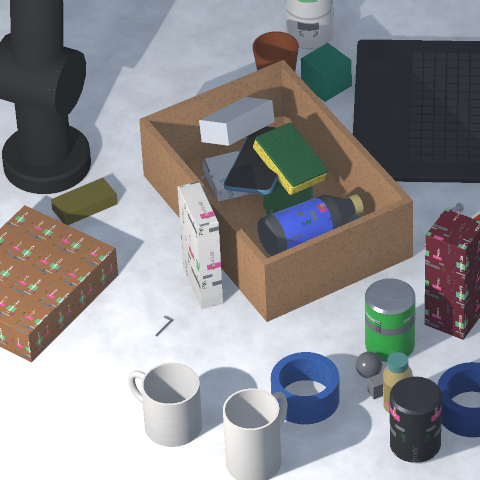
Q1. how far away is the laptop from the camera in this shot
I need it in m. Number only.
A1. 5.01

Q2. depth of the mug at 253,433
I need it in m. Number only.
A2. 4.37

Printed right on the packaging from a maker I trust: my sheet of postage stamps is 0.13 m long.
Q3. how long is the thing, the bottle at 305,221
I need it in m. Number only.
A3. 0.17

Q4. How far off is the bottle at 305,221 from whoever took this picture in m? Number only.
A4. 4.7

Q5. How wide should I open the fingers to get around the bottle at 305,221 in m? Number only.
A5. 0.05

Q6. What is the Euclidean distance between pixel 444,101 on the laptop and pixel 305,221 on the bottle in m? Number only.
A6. 0.42

